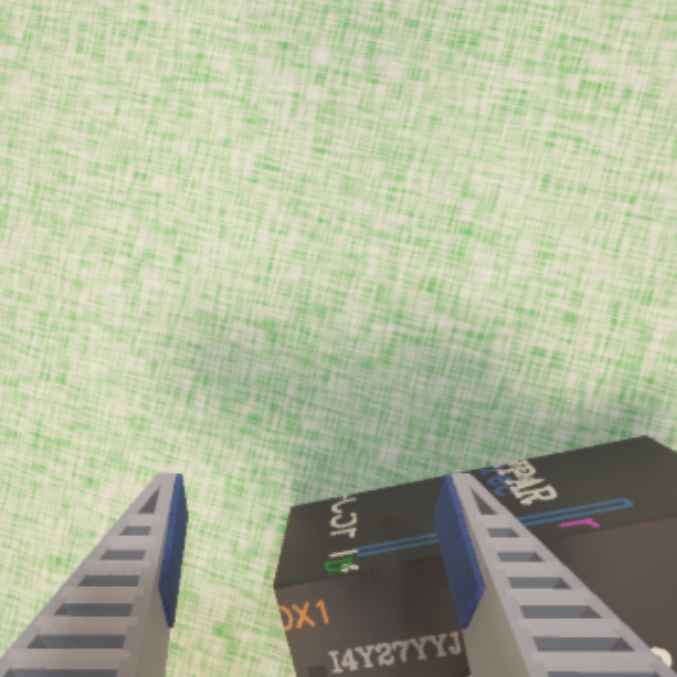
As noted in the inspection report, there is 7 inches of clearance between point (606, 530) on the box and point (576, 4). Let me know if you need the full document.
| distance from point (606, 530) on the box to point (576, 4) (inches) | 7 |
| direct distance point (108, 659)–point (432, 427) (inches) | 6 |
